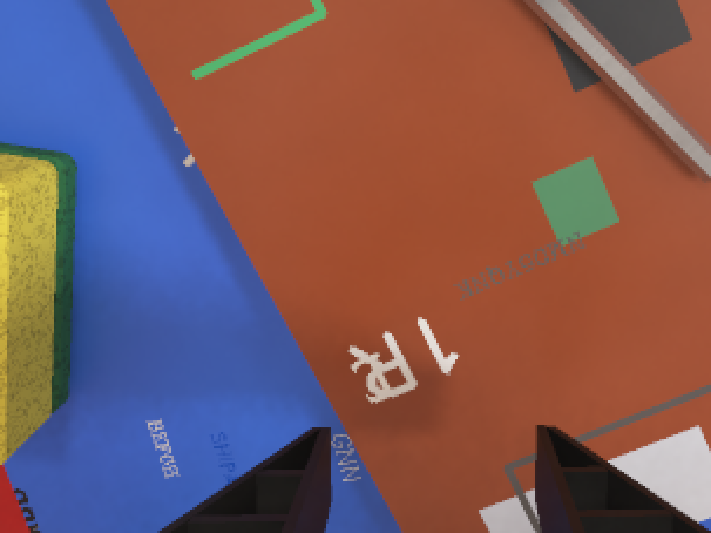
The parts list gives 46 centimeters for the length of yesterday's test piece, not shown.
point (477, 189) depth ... 14 centimeters
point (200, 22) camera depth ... 14 centimeters
